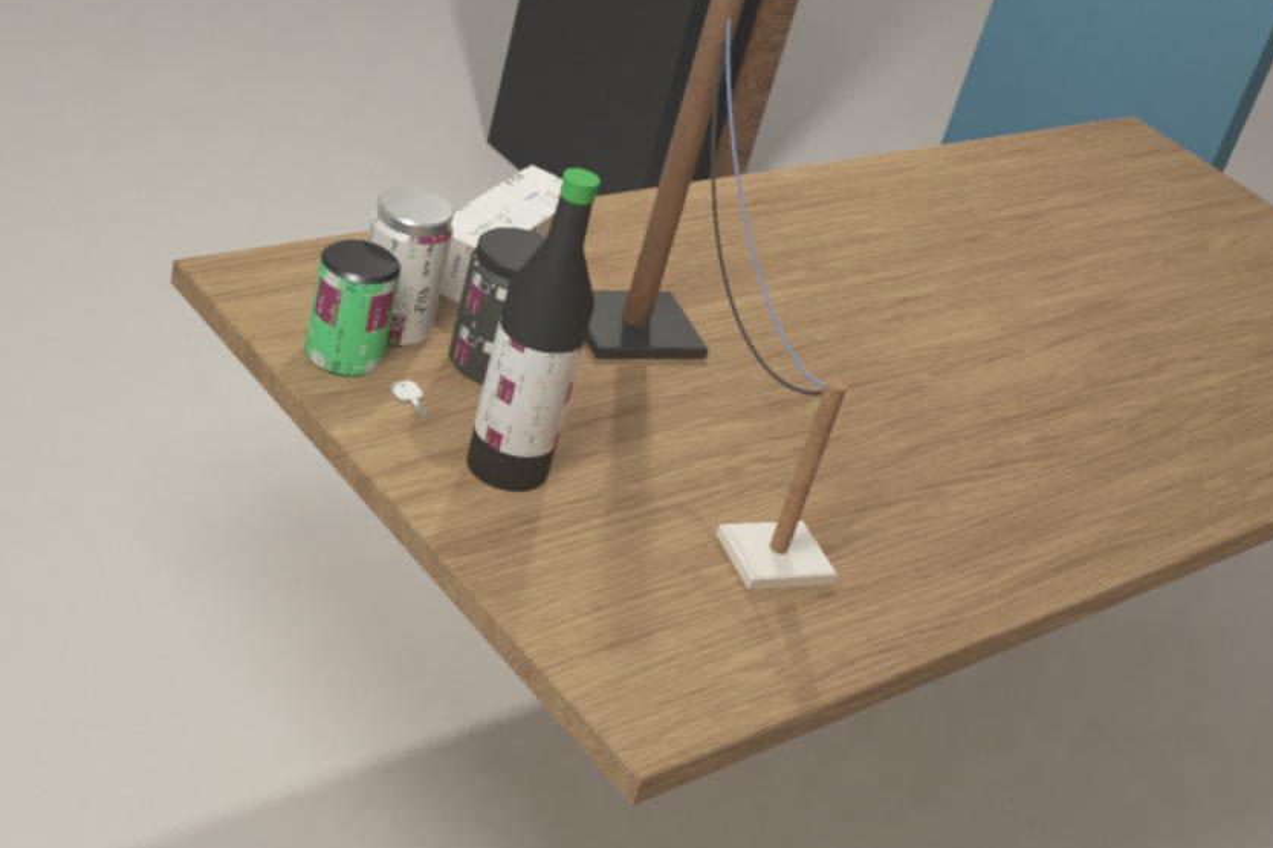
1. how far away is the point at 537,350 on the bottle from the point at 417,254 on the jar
0.23 m.
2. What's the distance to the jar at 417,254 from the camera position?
1.8 m.
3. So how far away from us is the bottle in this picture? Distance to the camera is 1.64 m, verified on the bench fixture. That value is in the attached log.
1.64 m.
